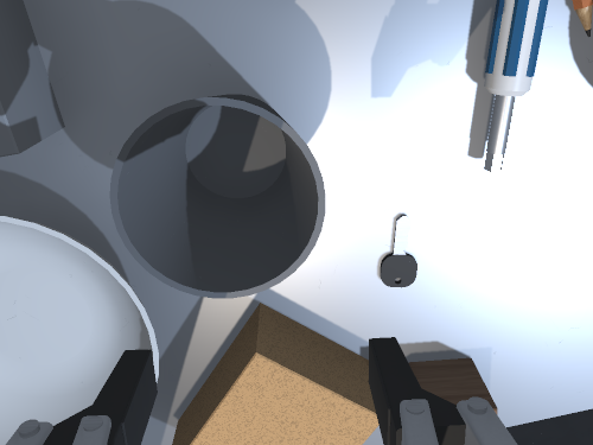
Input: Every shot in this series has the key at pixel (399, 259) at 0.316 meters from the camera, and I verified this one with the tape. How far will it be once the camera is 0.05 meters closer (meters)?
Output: 0.266
